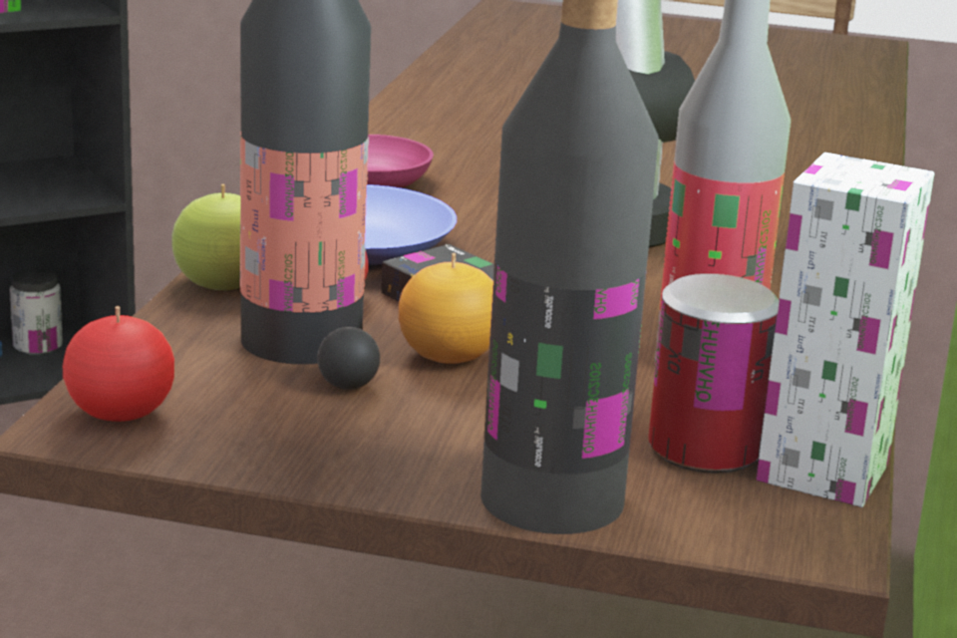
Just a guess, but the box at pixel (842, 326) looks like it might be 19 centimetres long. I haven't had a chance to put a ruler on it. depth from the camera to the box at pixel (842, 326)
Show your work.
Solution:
True span ~ 20.9 cm
Opposite edges: (814, 494), (866, 160)
Apparent span = sqrt((866 - 814)**2 + (494 - 160)**2) = 338 px
Focal length ~ 1780 px
Depth = focal length * true span / apparent span = 1780 * 20.9 / 338 = 110.1 cm
